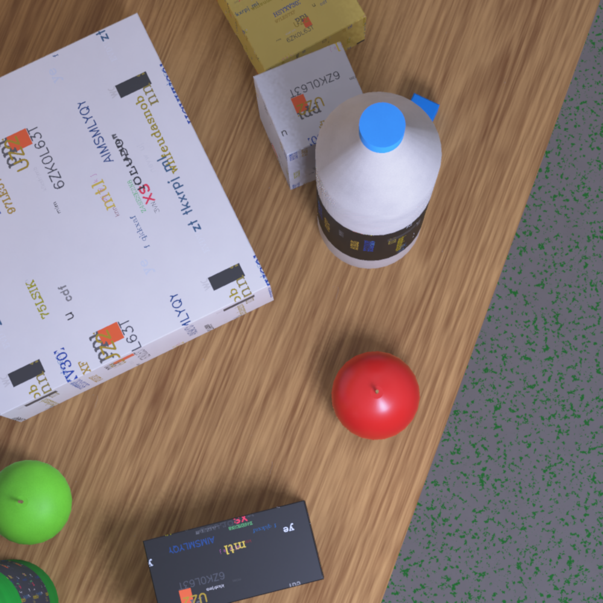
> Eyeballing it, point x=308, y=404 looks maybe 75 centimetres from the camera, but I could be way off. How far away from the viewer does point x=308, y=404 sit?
Approximately 130 centimetres.
